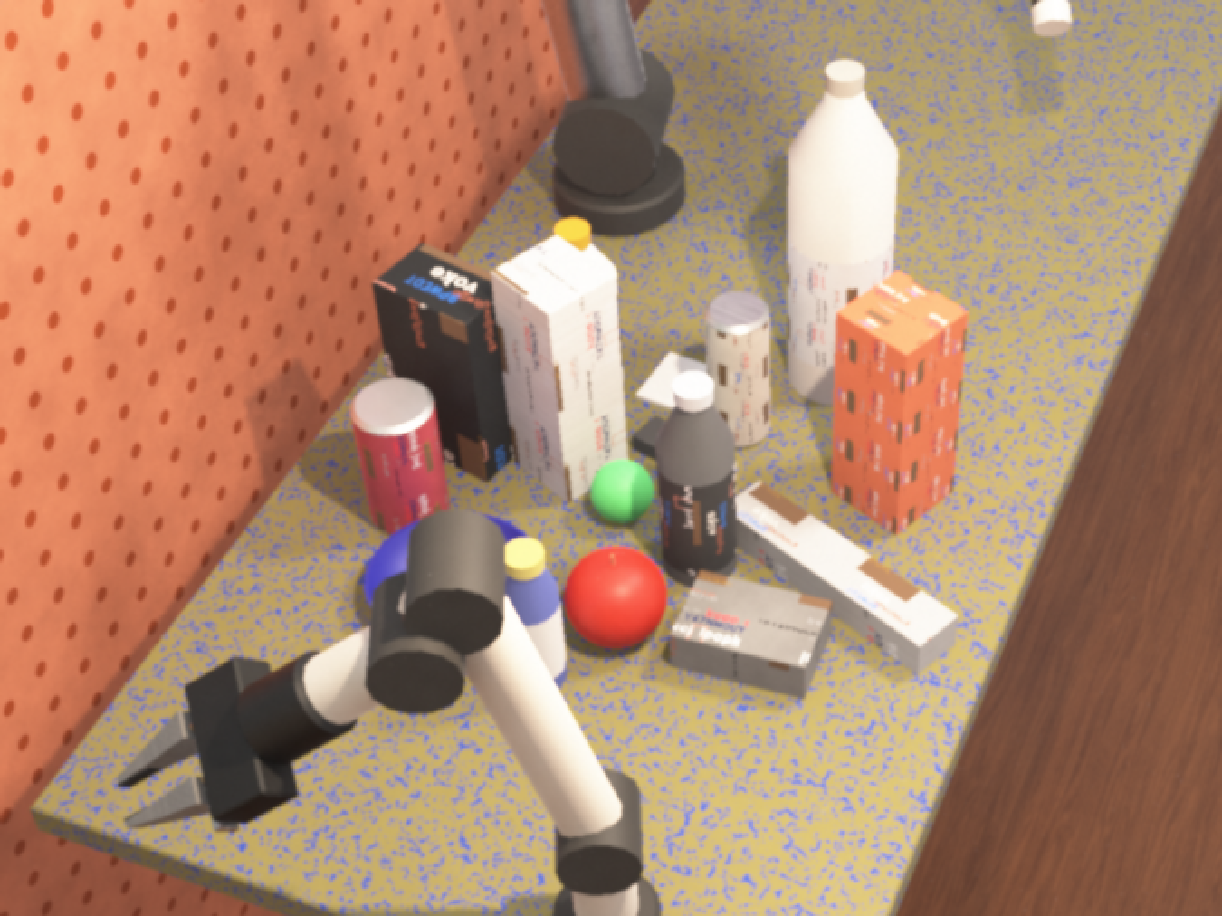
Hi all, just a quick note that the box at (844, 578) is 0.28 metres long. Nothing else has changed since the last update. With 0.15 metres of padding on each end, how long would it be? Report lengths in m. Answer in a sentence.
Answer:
That would be 0.58 metres.
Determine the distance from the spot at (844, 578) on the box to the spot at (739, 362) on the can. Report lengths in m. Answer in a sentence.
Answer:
I get 0.28 metres.
